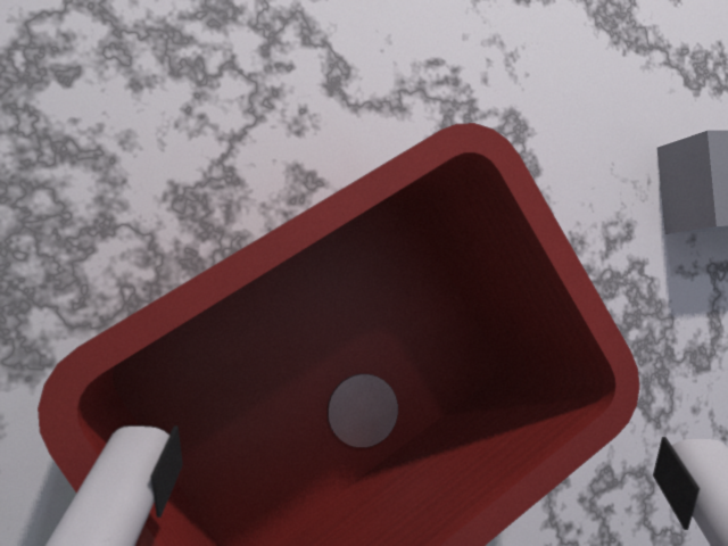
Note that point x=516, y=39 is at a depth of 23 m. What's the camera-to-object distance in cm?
That 23 m doesn't fit this picture. I'd estimate 23 cm.

